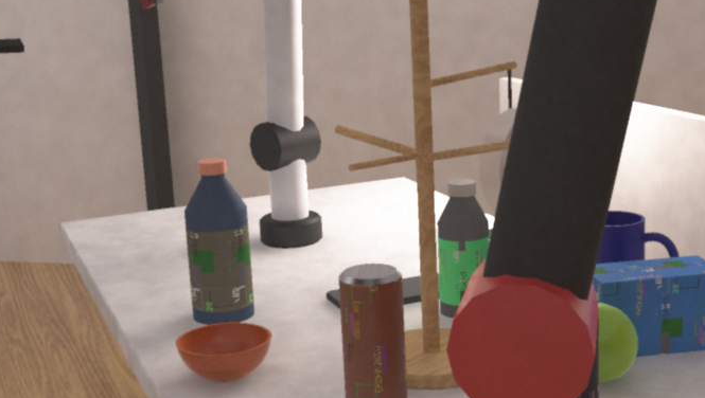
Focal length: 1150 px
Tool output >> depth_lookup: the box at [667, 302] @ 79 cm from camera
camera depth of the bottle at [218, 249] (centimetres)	89
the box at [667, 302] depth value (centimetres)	79
